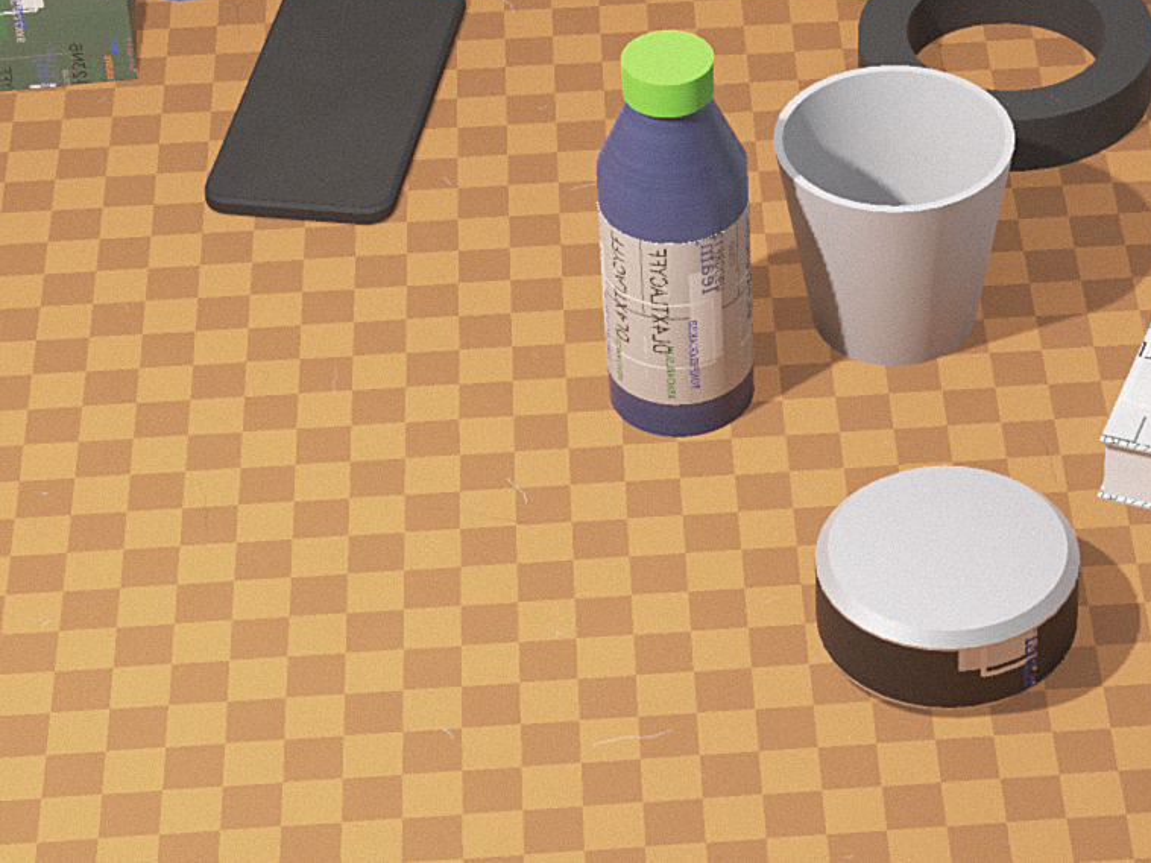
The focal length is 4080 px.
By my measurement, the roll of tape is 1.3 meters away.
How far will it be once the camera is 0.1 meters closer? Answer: 1.2 meters
